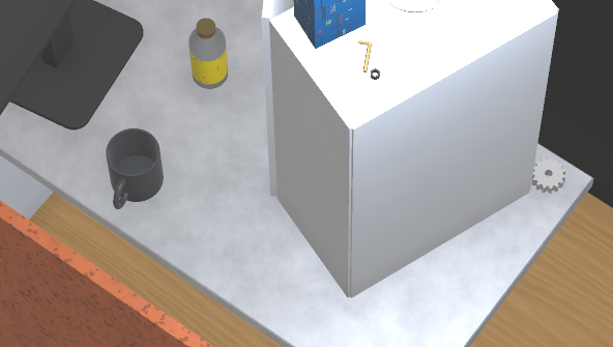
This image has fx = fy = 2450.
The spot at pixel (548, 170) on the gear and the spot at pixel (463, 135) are 0.37 m apart.
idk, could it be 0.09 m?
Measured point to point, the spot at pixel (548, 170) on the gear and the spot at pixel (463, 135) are 0.37 m apart.
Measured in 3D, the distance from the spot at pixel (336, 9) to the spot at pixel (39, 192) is 1.45 m.
